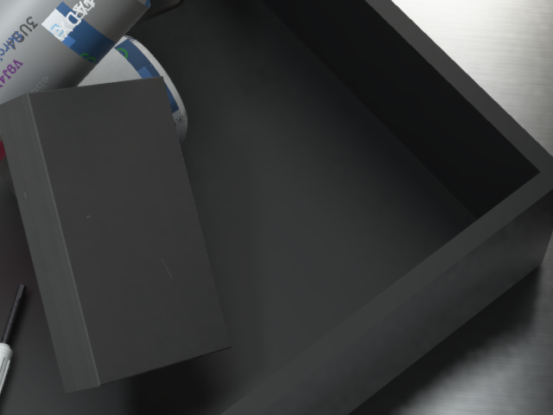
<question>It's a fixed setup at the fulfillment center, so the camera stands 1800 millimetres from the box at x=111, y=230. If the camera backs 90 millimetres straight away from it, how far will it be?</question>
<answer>1890 millimetres</answer>
